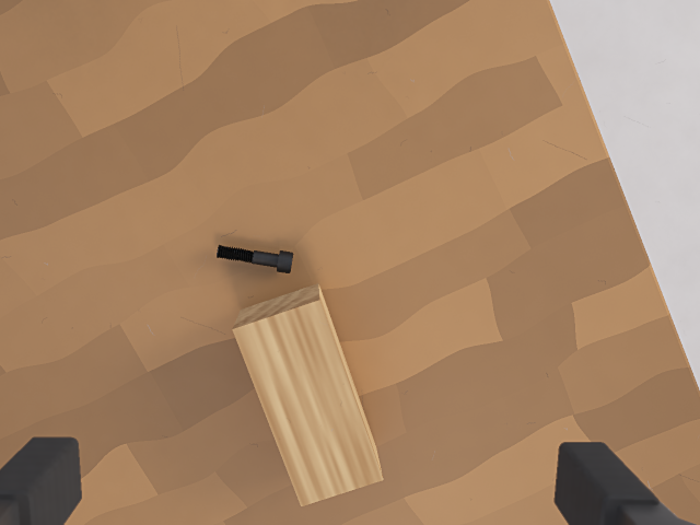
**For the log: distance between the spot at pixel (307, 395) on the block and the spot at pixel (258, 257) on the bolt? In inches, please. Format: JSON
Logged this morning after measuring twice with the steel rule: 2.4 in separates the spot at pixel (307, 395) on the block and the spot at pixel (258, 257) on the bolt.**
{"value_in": 2.4}

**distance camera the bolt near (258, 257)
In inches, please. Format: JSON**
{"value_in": 10}

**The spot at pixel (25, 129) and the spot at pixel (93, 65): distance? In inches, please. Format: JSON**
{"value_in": 1.5}

